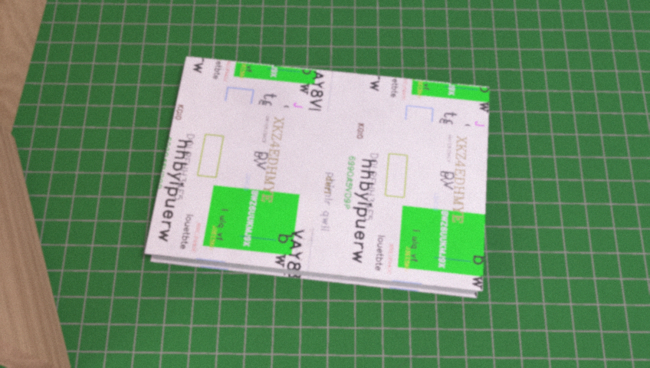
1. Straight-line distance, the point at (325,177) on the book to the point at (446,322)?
0.109 m
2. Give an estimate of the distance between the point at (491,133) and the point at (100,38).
0.263 m
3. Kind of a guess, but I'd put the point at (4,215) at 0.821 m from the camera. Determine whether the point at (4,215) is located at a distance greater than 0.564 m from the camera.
no
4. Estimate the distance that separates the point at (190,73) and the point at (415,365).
0.223 m
